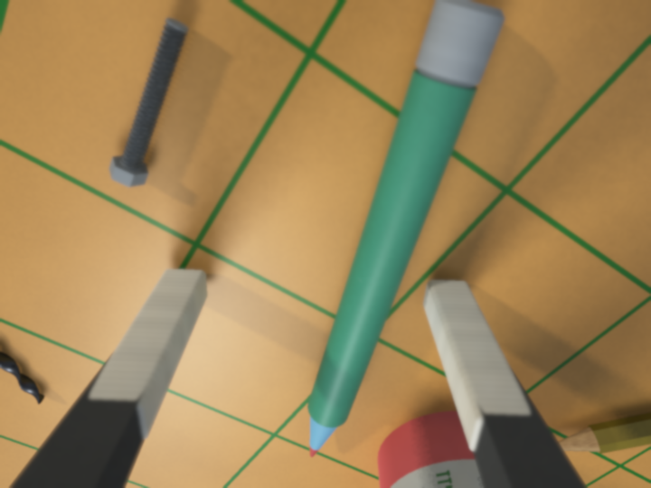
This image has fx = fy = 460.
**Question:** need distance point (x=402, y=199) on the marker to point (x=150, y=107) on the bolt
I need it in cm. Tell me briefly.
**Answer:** approx 4.8cm

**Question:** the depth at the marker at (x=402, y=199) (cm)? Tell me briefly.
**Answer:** The camera is 8.3cm from the marker at (x=402, y=199).

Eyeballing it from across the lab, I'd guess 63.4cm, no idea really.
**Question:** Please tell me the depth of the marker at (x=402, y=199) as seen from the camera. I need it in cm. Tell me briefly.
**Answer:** 8.3cm from the camera.

